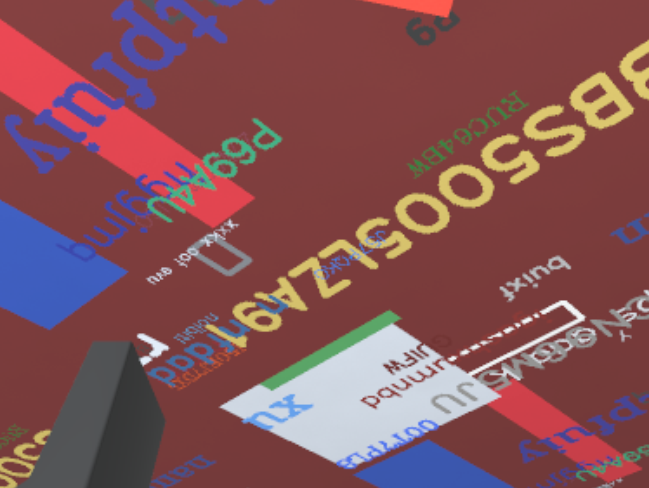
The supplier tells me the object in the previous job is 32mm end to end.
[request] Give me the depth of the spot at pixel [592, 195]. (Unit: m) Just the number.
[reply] 0.273
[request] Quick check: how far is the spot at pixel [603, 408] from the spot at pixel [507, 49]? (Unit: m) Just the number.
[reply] 0.23
